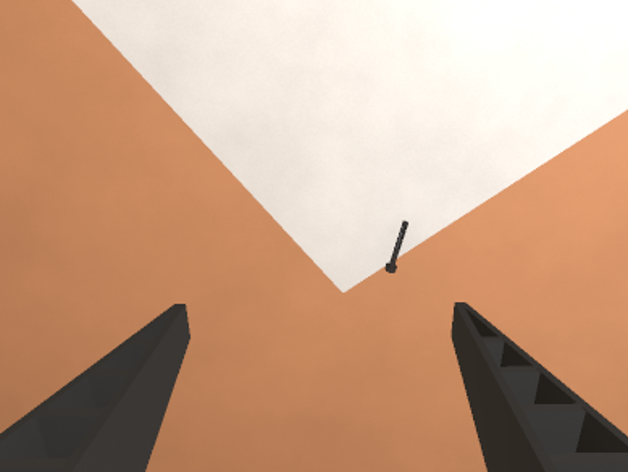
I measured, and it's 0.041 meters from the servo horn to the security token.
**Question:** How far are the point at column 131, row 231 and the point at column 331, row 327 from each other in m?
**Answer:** 0.114 meters.

